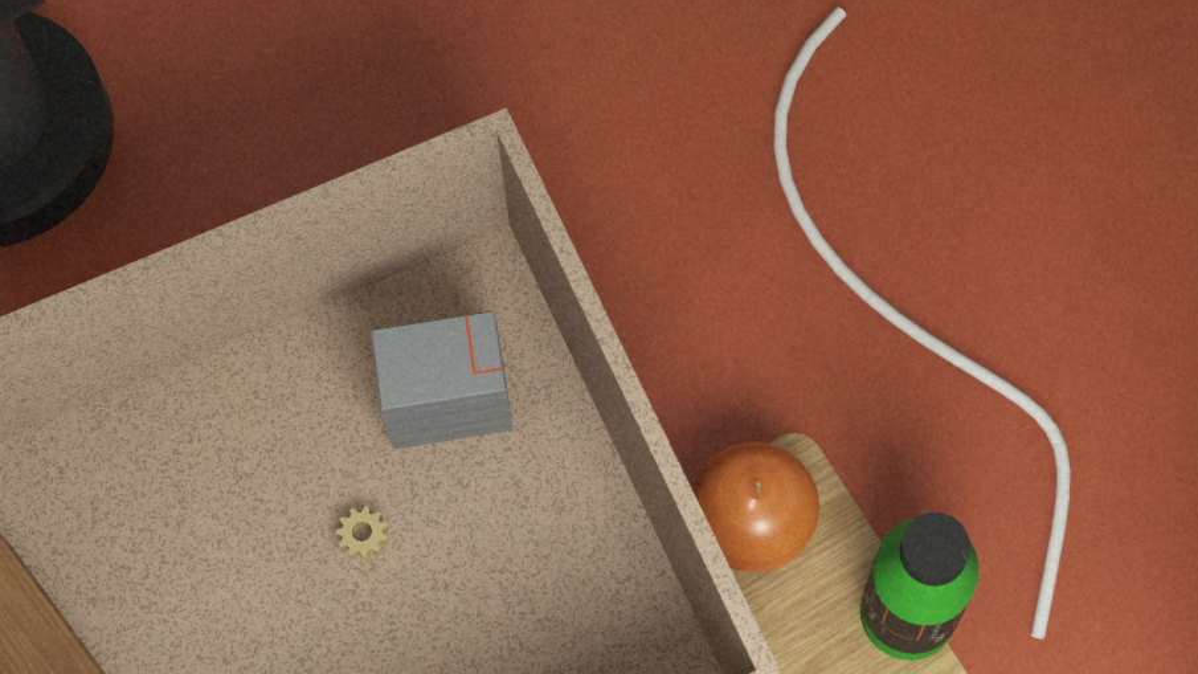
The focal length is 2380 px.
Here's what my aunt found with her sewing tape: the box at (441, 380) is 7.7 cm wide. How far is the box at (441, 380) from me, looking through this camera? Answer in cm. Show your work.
Actual size ≈ 7.7 cm (given)
Opposite edges: (379, 390), (503, 370)
Size in pixels = √((503 - 379)² + (390 - 370)²) = 126 px
Depth = focal length · actual size / size in pixels = 2380 · 7.7 / 126 = 145.4 cm
